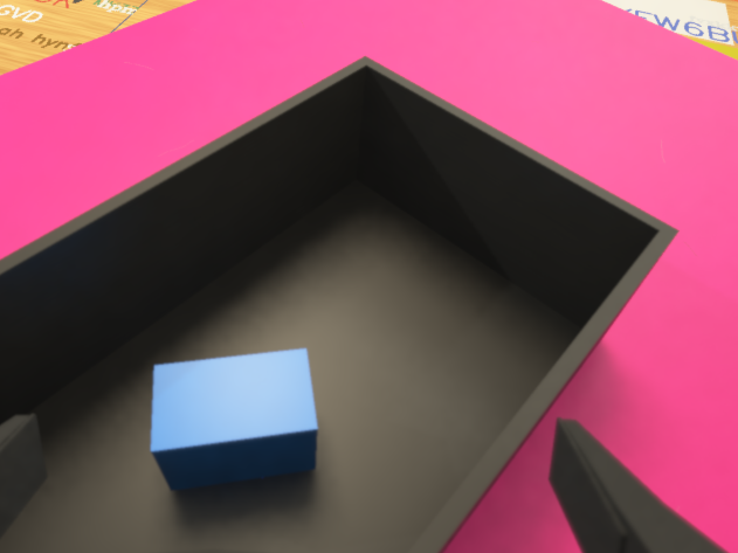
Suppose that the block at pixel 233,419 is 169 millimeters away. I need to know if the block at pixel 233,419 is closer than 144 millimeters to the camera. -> No
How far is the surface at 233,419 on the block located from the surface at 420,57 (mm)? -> About 263 millimeters
